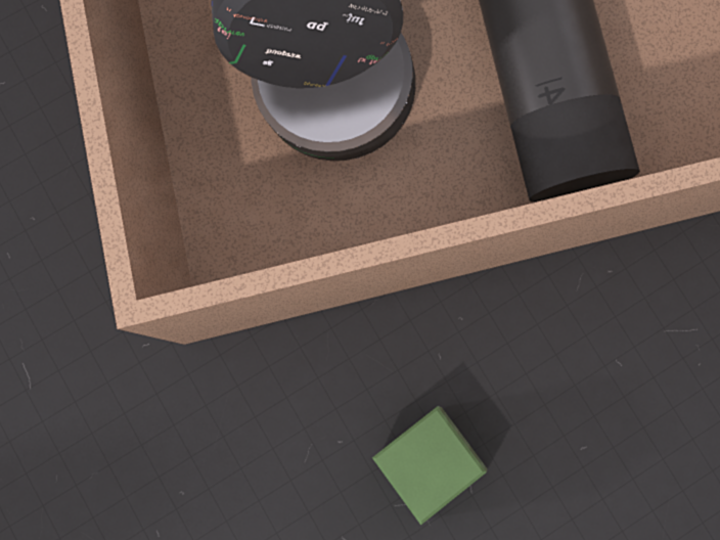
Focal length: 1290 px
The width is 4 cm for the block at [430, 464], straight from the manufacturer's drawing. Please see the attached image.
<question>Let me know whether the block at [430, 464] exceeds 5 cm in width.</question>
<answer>No.</answer>
